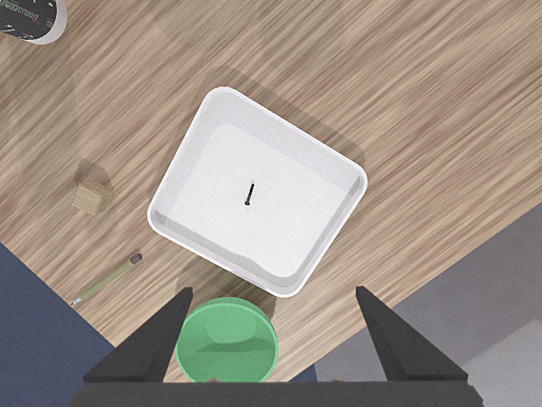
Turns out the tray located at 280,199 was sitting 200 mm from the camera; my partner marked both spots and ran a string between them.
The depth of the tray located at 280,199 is 200 mm.
